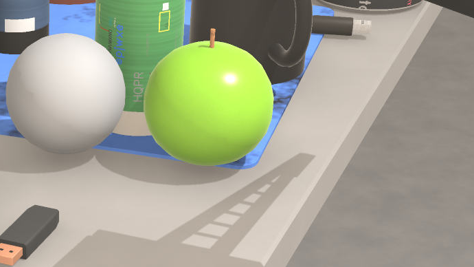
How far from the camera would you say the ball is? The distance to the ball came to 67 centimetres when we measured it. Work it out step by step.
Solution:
Depth = 67.0 cm (given)
There's nothing to calculate: the depth is 67.0 cm.
